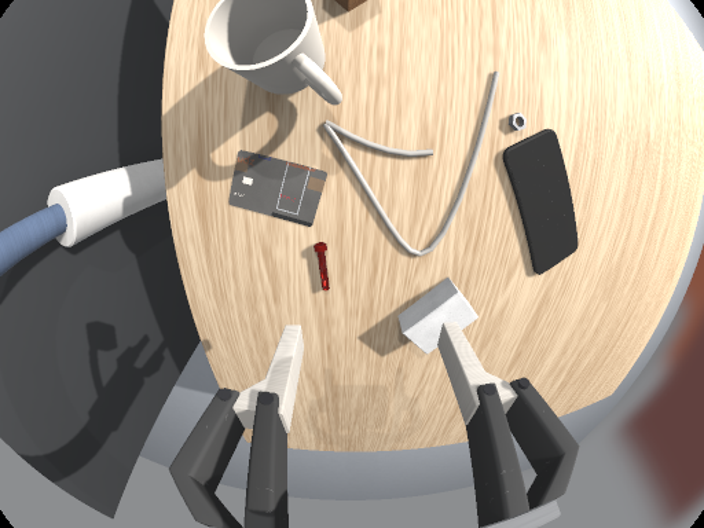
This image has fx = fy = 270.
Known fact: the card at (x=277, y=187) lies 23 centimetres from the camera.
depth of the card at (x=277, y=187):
23 centimetres
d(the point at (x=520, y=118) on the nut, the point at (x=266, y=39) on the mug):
25 centimetres
